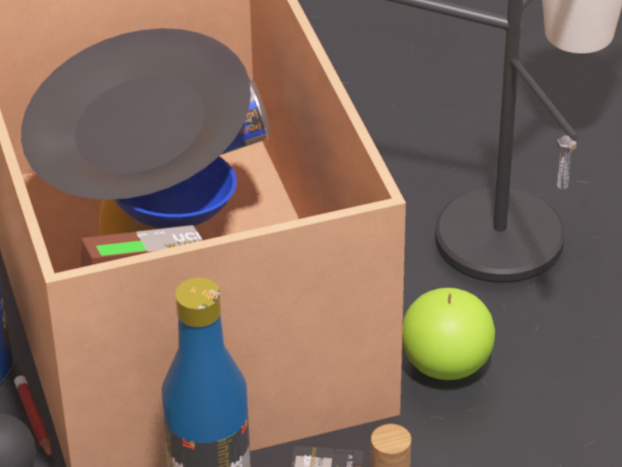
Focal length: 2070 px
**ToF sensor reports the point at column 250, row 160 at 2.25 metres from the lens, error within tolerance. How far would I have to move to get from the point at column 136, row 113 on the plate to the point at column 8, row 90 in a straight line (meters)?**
The 3D distance between the point at column 136, row 113 on the plate and the point at column 8, row 90 comes to 0.2 metres.

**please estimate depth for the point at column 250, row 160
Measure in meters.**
Along the camera's viewing axis, the point at column 250, row 160 is 2.25 metres out.

